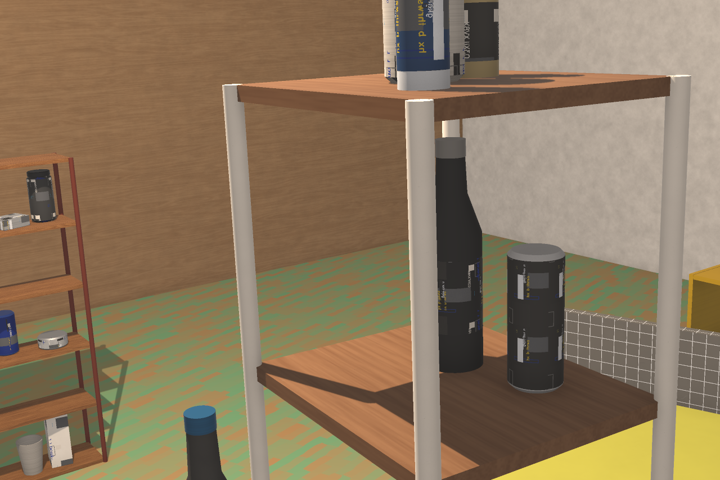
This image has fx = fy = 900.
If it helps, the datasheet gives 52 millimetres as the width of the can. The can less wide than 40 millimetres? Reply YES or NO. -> NO
